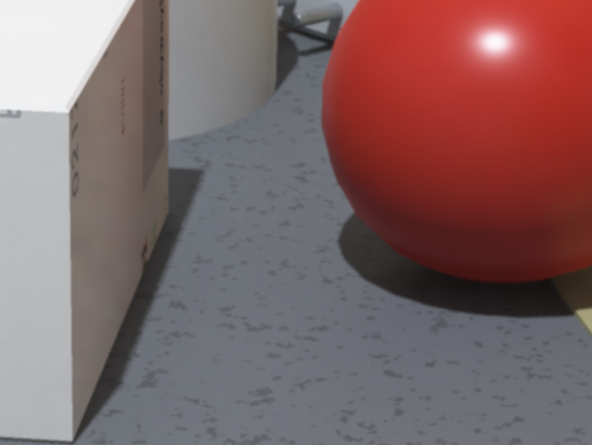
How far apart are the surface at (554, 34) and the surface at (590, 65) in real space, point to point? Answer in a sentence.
In the real scene, the surface at (554, 34) and the surface at (590, 65) are separated by 0.9 cm, point to point.
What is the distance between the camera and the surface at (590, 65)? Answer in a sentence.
The distance from the camera to the surface at (590, 65) is 49.5 cm.
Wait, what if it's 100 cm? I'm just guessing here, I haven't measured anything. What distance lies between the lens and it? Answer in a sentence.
The camera sees the surface at (590, 65) at a depth of 49.5 cm.
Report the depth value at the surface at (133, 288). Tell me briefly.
The depth of the surface at (133, 288) is 52.3 cm.
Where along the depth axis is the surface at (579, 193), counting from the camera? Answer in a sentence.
The surface at (579, 193) has a depth from the camera of 49.8 cm.
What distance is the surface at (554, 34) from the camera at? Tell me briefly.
The camera depth at the surface at (554, 34) is 49.4 cm.
